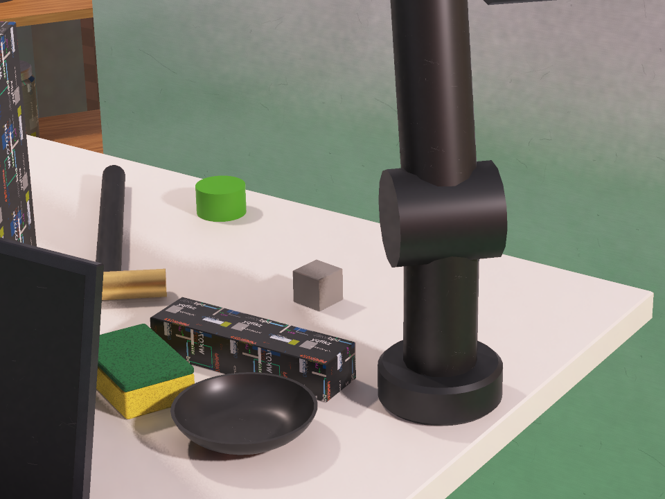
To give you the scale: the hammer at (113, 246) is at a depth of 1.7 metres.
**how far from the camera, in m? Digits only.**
1.7

